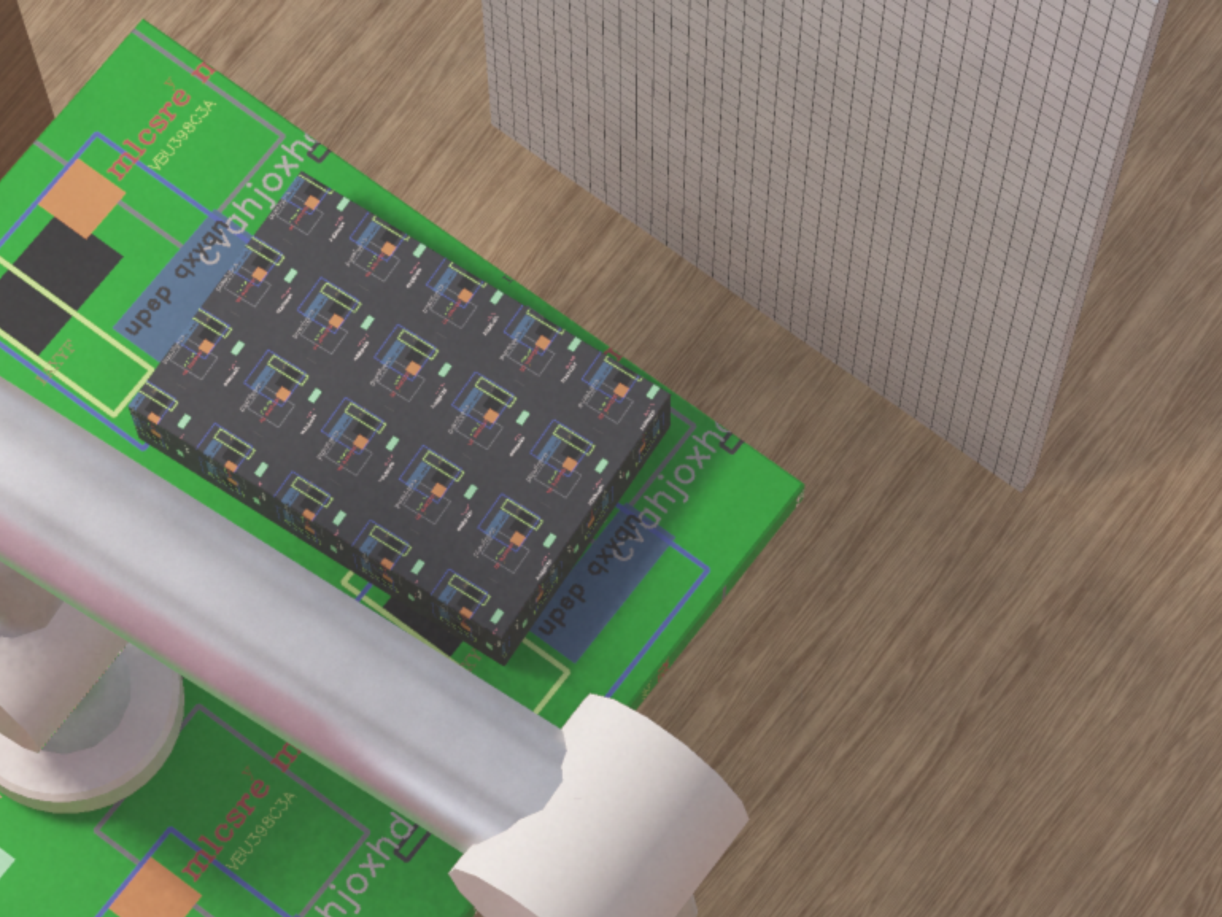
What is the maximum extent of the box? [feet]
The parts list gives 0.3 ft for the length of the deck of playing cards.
1 ft
